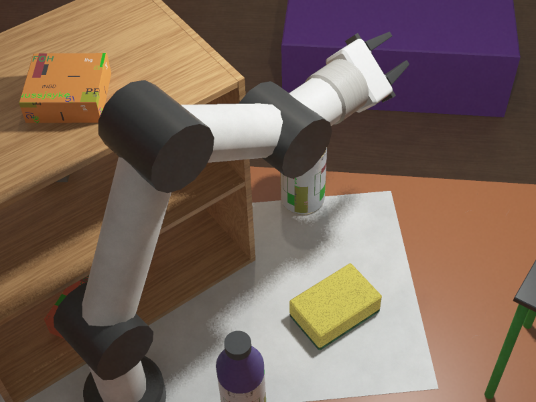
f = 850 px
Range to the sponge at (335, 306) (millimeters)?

1108

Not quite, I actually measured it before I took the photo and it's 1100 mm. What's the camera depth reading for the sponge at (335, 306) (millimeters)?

1100

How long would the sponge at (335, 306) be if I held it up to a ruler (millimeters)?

109

